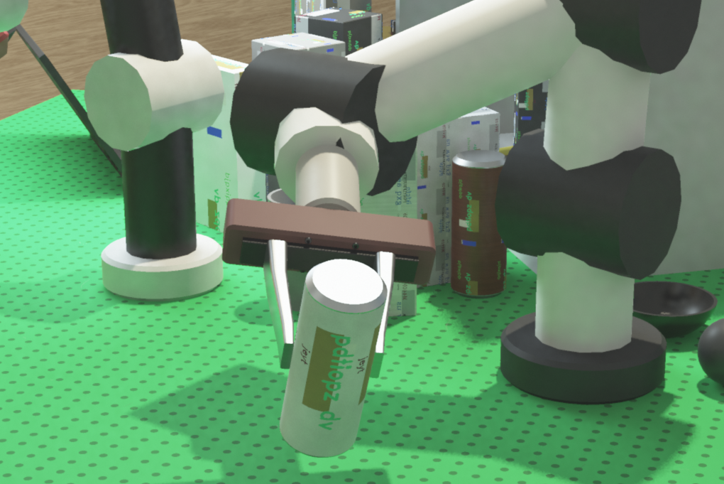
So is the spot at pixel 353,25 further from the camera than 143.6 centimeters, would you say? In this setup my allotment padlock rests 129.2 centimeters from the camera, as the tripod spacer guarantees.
Yes
